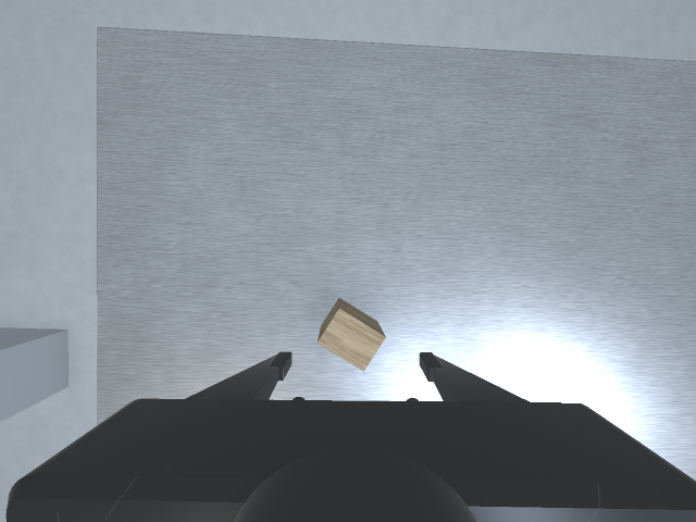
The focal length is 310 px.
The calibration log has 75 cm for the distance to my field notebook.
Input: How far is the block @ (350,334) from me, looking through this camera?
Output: 27.3 cm
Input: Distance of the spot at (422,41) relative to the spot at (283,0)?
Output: 55.9 cm
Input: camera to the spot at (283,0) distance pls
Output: 118.7 cm
